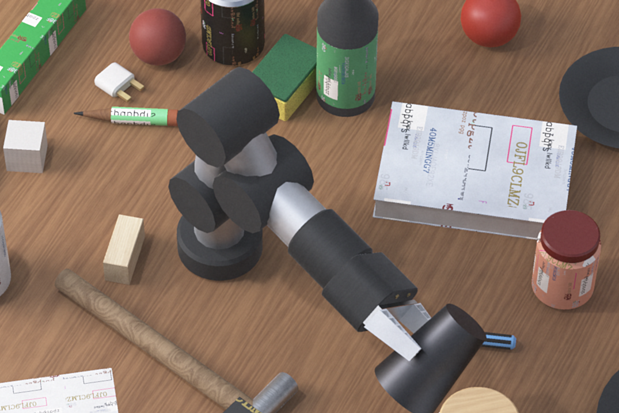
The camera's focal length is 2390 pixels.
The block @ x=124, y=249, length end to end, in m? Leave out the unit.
0.07
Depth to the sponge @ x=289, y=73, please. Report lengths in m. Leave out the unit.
2.74
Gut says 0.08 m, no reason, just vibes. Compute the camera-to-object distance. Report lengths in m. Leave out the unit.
2.74
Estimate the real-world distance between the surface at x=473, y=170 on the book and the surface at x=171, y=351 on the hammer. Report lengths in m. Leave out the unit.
0.41
